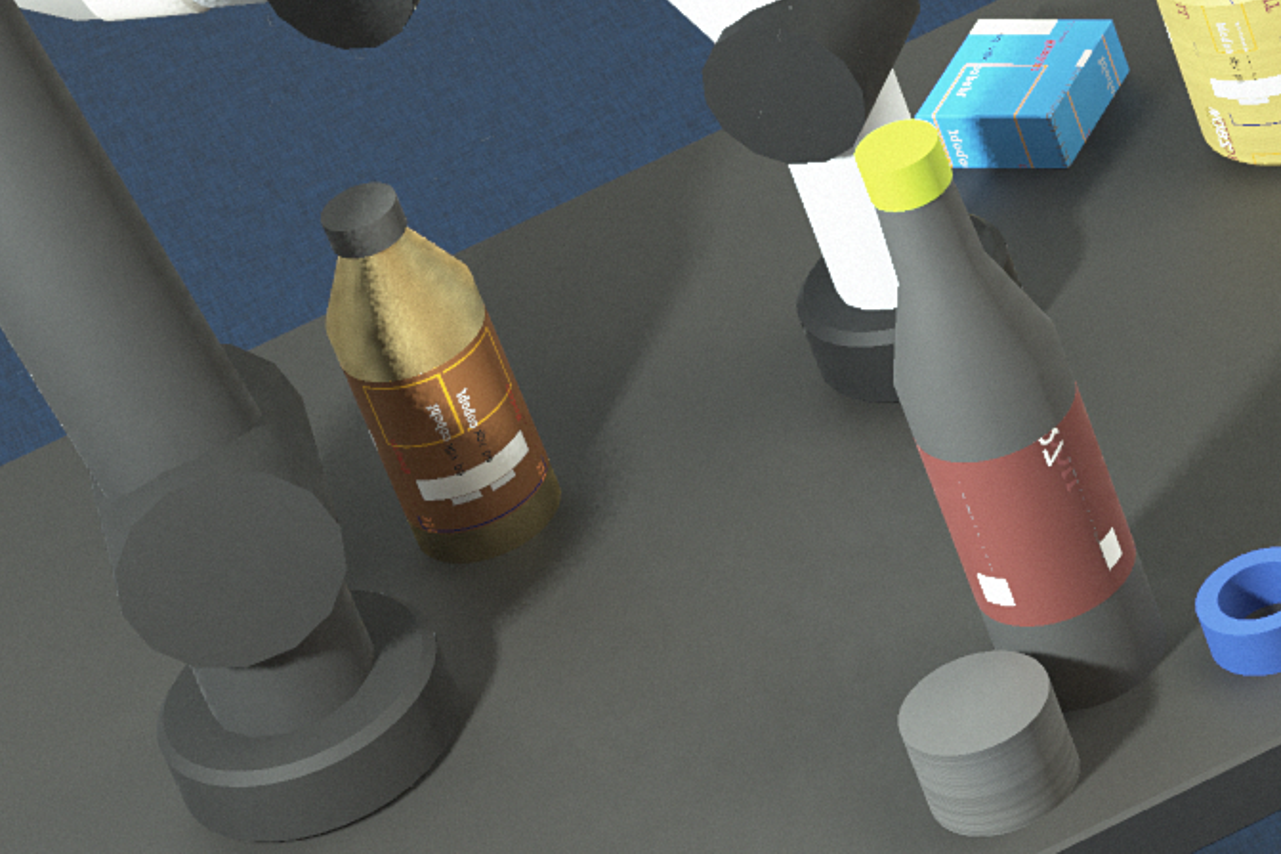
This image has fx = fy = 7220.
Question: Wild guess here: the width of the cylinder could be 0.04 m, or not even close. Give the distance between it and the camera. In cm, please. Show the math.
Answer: Real size ≈ 5.5 cm
Edges: (915, 771), (1063, 715)
Apparent size = √((1063 − 915)² + (771 − 715)²) = 158 px
Distance from the camera = focal length × real size / apparent size = 7220 × 5.5 / 158 = 251.3 cm
